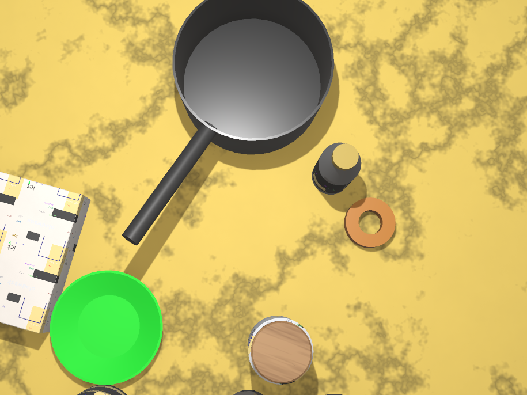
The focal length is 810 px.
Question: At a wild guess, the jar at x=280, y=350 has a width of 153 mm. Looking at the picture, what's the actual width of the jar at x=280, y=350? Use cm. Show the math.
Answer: Distance from the camera ≈ 92.9 cm
Endpoints: (247, 350), (313, 350)
Apparent size = 313 − 247 = 66 px
Physical size = distance from the camera × apparent size / focal length = 92.9 × 66 / 810 = 7.6 cm
